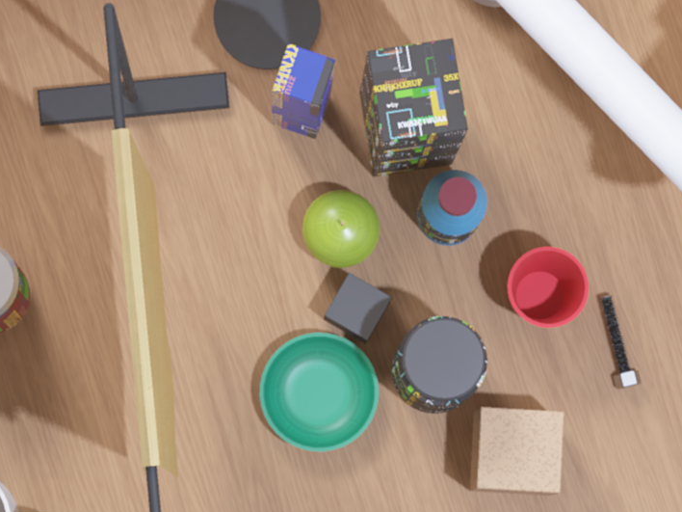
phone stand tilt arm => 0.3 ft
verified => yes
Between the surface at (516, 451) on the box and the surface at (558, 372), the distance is 0.4 ft.
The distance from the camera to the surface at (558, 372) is 8.1 ft.
